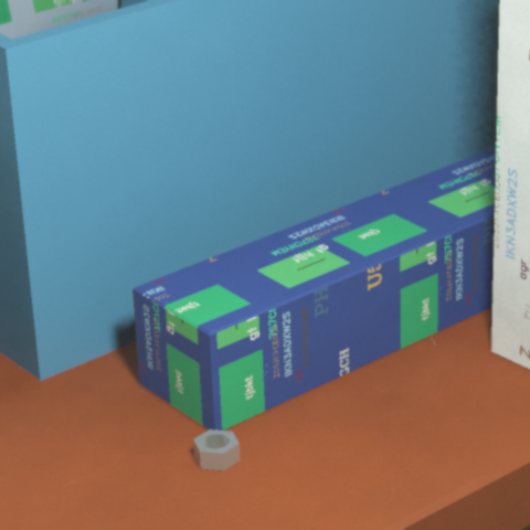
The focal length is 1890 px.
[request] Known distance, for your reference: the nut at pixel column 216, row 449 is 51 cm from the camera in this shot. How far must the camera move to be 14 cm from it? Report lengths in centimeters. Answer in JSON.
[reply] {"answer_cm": 37}
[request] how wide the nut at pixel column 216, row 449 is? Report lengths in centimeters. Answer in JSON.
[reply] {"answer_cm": 1.2}
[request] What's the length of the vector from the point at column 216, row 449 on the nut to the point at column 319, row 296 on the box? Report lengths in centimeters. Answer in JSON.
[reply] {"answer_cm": 5.5}
